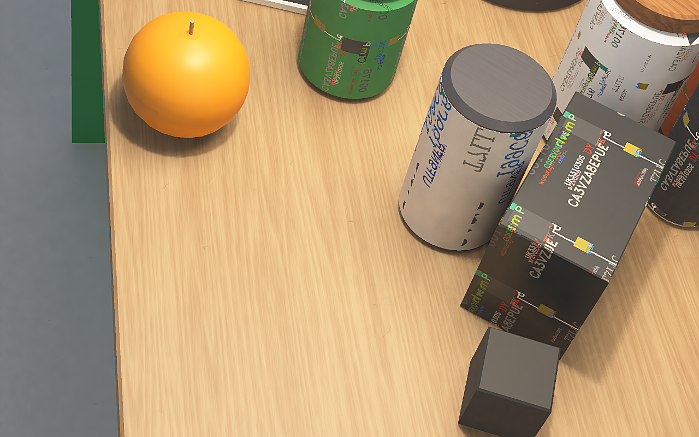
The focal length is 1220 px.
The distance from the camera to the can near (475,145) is 670 mm.
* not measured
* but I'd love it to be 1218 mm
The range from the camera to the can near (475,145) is 670 mm.
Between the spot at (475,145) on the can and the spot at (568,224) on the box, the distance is 67 mm.
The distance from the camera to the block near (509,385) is 654 mm.
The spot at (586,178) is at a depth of 693 mm.
